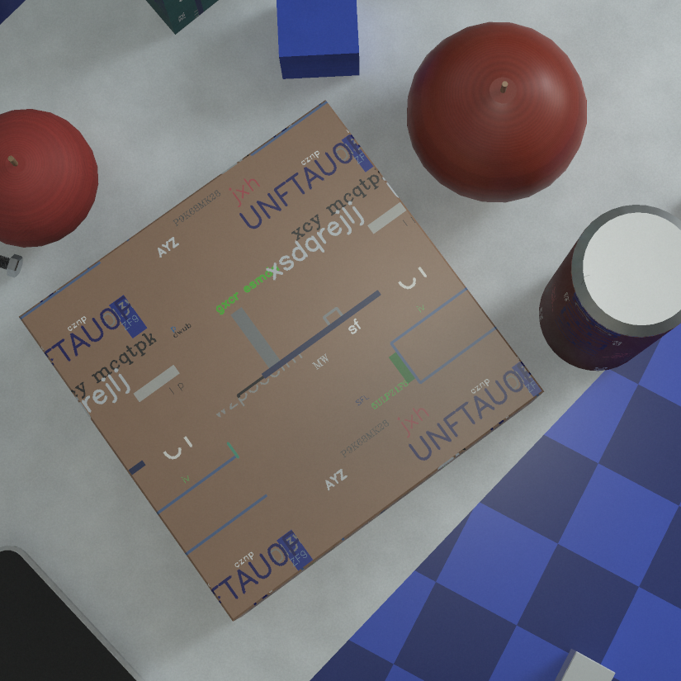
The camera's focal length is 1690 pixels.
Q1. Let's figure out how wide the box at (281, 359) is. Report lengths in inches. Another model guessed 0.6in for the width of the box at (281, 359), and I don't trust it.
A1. around 6.5in

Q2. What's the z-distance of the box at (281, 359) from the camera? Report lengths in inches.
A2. around 29in

